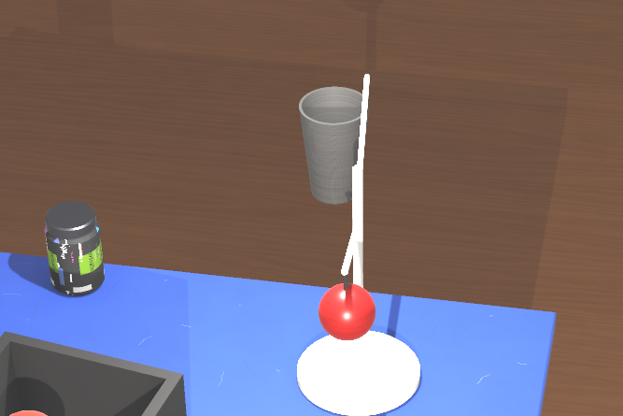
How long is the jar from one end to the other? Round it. 11 cm.
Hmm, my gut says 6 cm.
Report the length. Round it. 11 cm.
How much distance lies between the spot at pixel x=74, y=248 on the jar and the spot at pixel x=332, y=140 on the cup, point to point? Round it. 36 cm.
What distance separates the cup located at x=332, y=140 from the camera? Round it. 208 cm.
